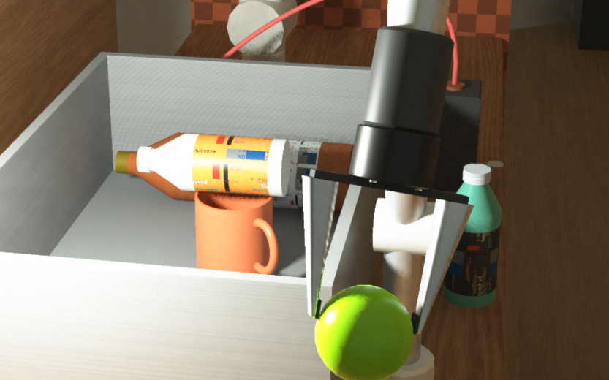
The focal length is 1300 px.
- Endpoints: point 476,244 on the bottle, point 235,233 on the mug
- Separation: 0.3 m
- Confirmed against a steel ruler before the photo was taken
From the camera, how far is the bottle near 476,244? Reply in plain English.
Depth: 1.6 m.
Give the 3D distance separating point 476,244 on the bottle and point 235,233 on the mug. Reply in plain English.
You said it's 0.3 m.
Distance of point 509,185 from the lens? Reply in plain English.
4 m from the camera.
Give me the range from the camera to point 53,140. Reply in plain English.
1.7 m from the camera.
